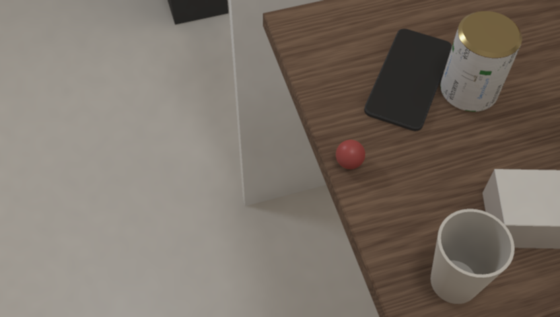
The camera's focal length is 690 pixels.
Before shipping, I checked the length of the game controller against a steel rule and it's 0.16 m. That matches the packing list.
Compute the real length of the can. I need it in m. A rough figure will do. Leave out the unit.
0.13
